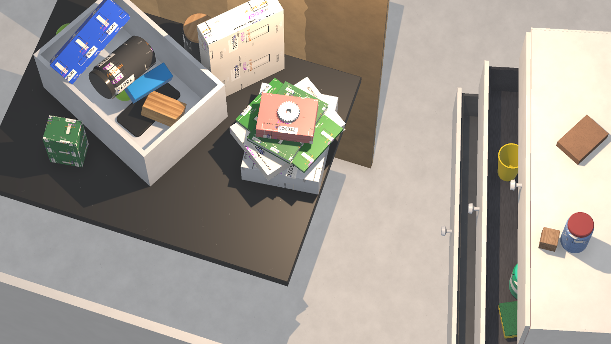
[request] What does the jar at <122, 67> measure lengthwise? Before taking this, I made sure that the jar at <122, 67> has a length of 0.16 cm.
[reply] Roughly 0.16 m. The 0.16 cm figure must have the wrong number or unit.
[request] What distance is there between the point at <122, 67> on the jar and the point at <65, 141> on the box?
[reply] 0.22 m
